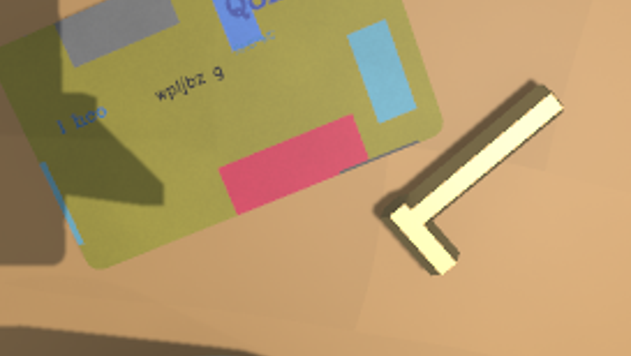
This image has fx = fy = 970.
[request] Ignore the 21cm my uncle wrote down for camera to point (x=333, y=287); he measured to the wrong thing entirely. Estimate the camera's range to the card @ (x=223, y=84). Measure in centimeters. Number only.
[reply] 21.1
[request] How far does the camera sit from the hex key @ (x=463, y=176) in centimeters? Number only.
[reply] 21.5
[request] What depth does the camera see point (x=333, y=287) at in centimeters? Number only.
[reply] 22.5
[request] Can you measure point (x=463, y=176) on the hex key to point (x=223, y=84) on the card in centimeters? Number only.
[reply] 5.6
